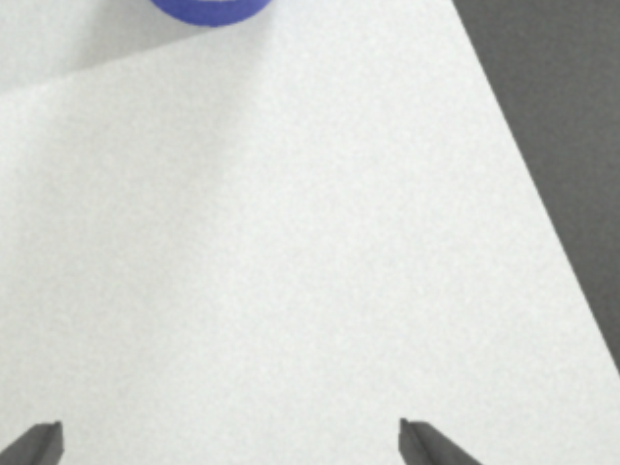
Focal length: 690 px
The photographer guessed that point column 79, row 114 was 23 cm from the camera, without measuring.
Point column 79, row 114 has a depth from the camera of 18.7 cm.
